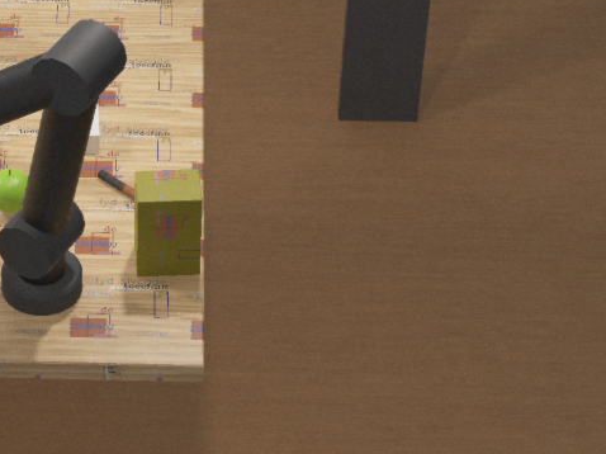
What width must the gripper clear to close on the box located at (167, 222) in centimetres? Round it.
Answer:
8 cm
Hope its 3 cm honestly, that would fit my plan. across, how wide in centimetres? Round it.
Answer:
8 cm
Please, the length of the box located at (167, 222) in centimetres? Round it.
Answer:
14 cm
